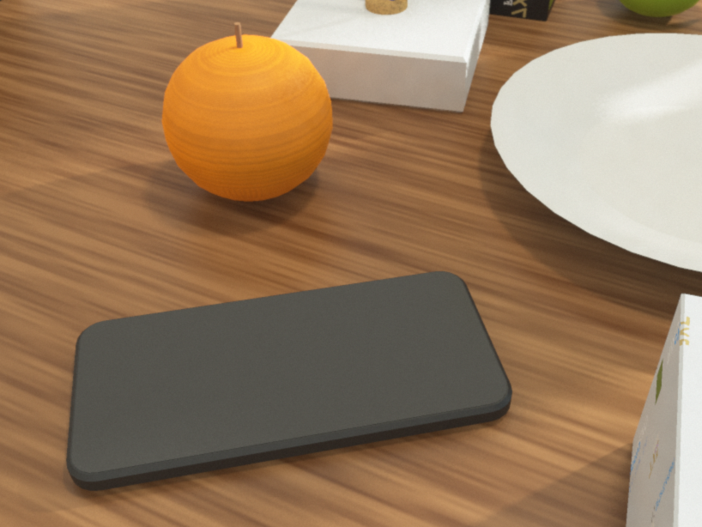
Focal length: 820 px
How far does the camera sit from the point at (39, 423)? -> The distance from the camera to the point at (39, 423) is 277 mm.
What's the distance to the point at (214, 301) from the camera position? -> The range from the camera to the point at (214, 301) is 319 mm.
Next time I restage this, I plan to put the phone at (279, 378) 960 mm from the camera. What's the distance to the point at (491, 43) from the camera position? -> Relative to the camera, the point at (491, 43) sits at a depth of 479 mm.
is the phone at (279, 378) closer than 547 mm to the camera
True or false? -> True
